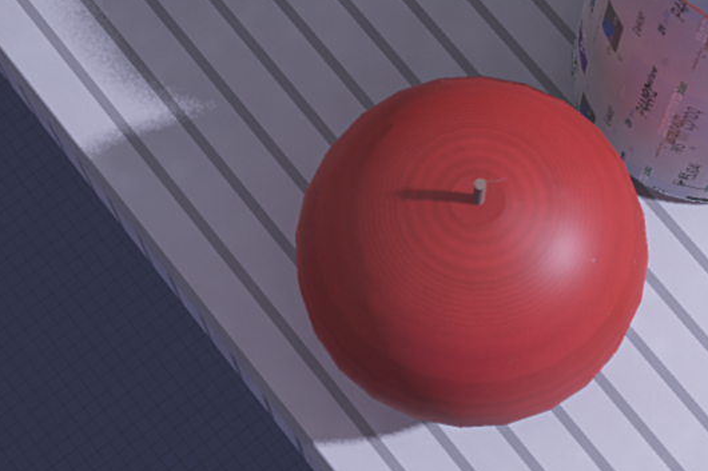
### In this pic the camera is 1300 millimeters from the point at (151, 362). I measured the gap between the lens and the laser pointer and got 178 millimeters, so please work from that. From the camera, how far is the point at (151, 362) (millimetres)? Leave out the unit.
1300

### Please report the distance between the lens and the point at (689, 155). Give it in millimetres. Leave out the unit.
427

